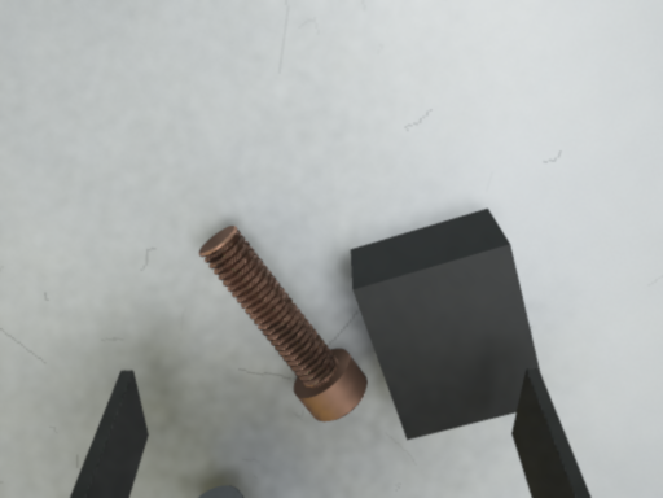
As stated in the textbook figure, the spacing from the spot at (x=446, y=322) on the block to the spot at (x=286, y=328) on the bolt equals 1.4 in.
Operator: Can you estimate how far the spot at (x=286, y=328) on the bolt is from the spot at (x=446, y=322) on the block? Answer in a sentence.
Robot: It's 1.4 in.
